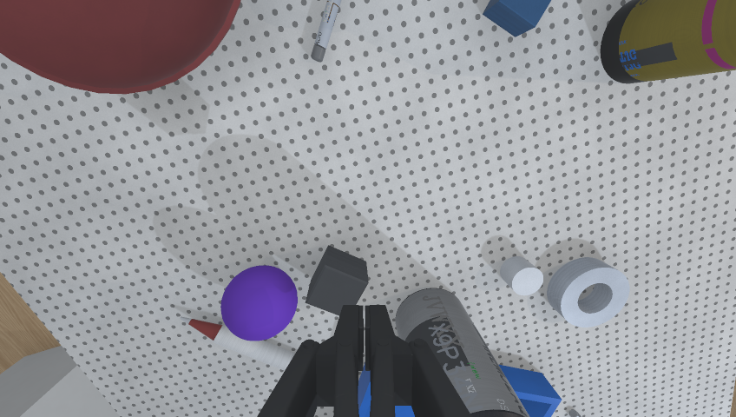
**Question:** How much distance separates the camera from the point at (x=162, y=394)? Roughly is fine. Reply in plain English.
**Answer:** The point at (x=162, y=394) sits about 28 centimeters away.

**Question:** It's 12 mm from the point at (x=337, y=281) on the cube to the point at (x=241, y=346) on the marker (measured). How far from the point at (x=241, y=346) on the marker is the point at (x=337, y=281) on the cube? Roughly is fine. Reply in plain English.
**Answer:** That 12 mm doesn't fit this picture. I'd estimate 12 centimeters.

